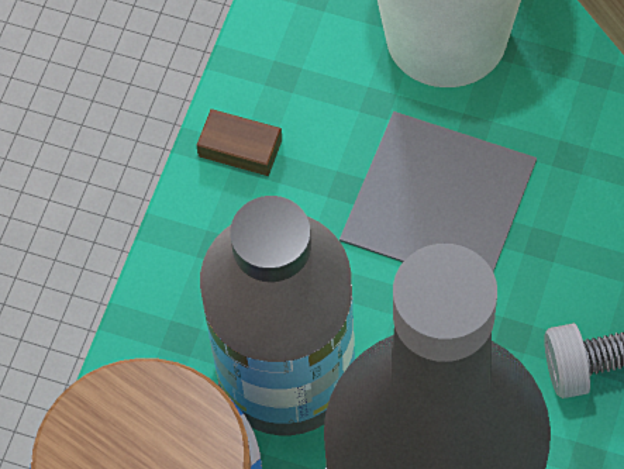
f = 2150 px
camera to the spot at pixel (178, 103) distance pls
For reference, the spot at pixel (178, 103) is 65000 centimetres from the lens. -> Roughly 205.4 centimetres. The 65000 centimetres figure must have the wrong number or unit.
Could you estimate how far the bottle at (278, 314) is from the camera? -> 82.1 centimetres
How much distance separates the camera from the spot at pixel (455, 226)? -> 95.4 centimetres
